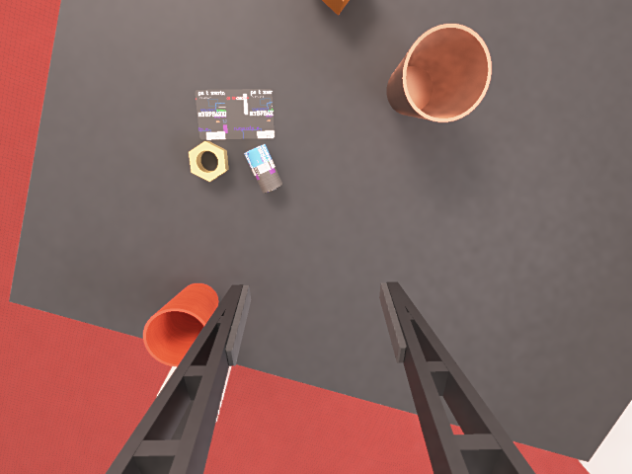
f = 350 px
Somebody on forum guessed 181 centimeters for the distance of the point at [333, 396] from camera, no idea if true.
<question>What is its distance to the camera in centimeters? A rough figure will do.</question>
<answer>~144 centimeters</answer>
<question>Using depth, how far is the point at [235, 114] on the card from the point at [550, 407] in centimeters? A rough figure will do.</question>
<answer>~63 centimeters</answer>
